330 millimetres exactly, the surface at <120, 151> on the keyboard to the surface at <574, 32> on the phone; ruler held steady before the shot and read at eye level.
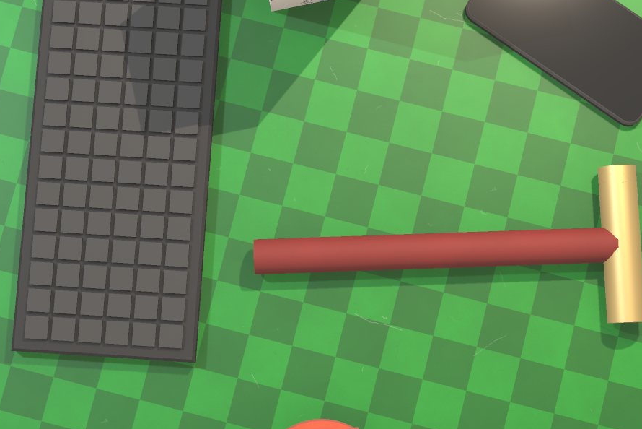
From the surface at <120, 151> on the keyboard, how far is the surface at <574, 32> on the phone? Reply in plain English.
Straight line: 330 millimetres.

